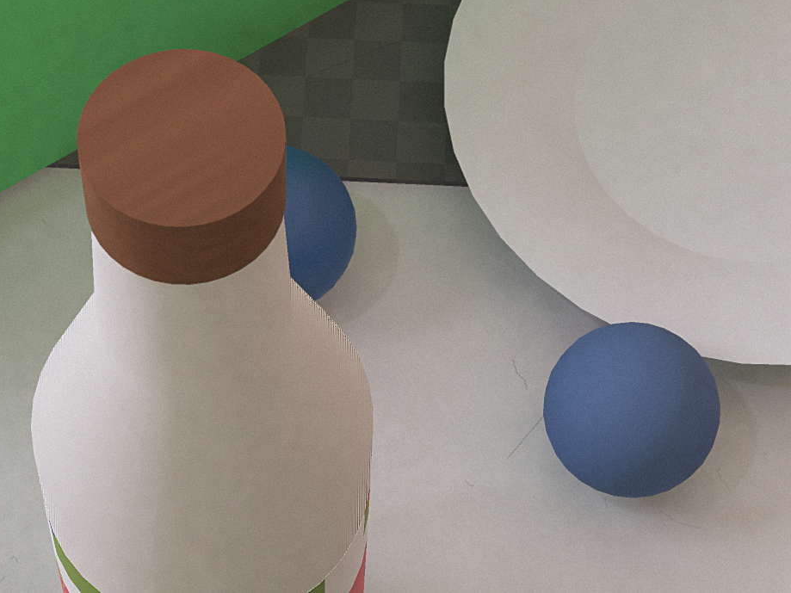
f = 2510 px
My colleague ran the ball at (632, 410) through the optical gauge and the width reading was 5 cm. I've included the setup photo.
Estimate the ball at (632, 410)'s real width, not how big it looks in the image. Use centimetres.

5 cm

